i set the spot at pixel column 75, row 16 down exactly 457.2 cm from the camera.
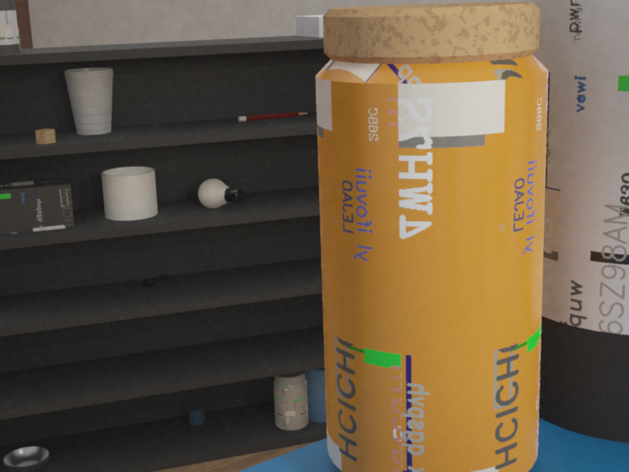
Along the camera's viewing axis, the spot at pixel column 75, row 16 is 457.2 cm out.
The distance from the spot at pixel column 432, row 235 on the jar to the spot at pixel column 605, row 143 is 9 cm.
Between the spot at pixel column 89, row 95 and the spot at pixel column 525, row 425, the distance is 158.6 cm.
